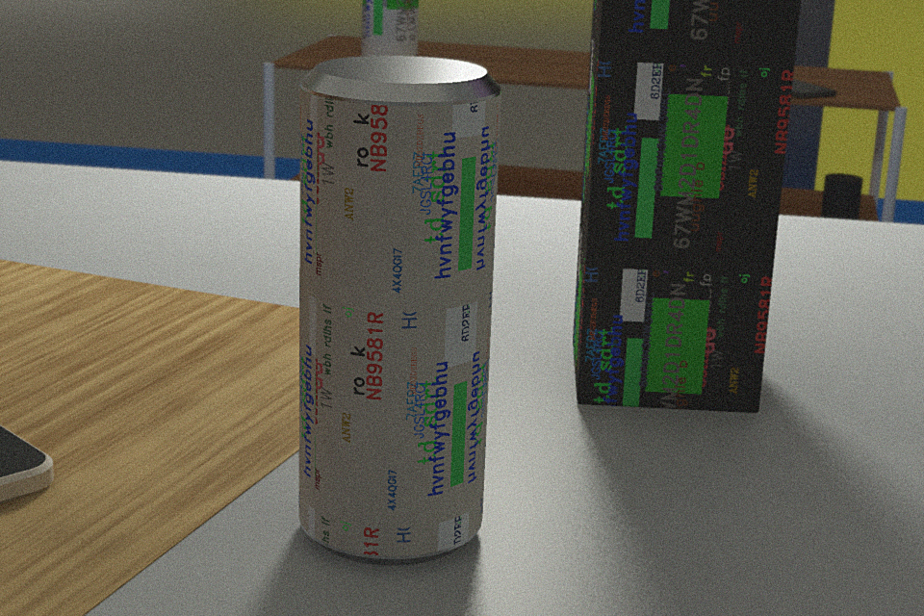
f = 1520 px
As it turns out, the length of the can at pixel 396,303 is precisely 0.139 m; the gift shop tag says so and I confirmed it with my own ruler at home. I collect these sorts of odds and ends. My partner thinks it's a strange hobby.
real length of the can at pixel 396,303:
0.139 m
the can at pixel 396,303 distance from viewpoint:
0.395 m
